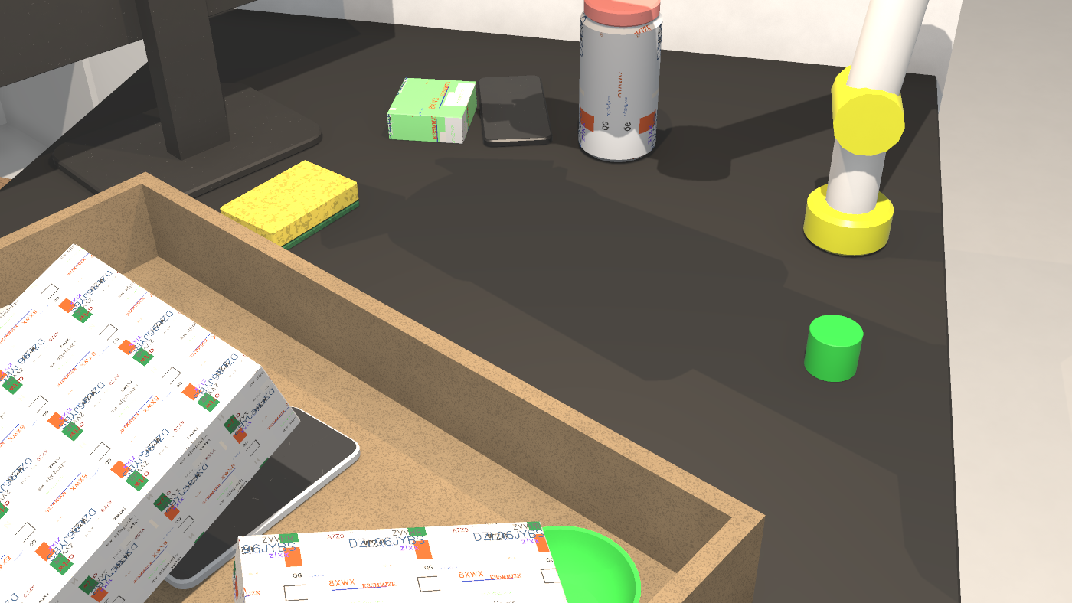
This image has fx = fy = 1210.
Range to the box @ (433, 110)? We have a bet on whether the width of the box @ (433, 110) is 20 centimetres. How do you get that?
Actual size ≈ 8.3 cm
Opposite edges: (390, 108), (474, 113)
Size in pixels = √((474 − 390)² + (113 − 108)²) = 84 px
Depth = focal length × actual size ÷ size in pixels = 1210 × 8.3 ÷ 84 = 119.6 cm
